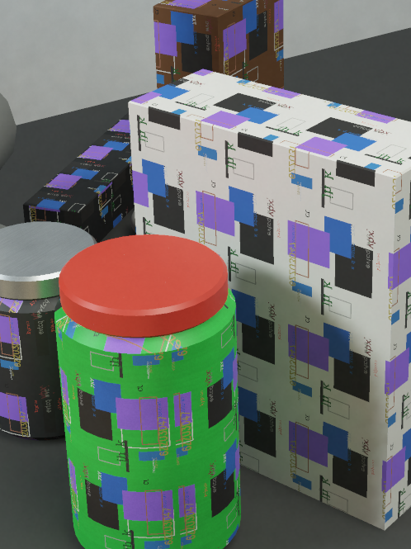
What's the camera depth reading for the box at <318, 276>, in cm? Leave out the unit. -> 70.2
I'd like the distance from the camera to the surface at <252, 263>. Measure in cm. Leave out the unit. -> 72.9
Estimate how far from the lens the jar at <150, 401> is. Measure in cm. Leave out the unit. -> 66.4
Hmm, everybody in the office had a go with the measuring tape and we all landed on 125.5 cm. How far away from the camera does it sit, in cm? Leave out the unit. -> 125.5
